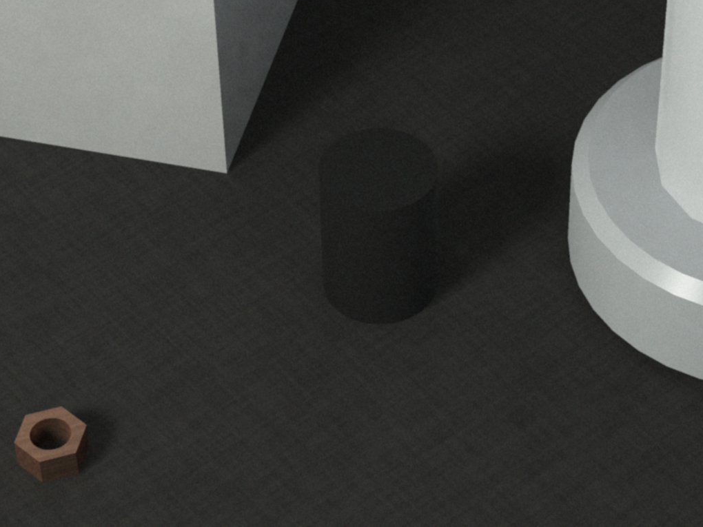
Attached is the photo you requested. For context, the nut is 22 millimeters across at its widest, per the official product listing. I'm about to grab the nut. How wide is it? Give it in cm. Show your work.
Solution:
True size ≈ 2.2 cm (from the question)
So the width is 2.2 cm.
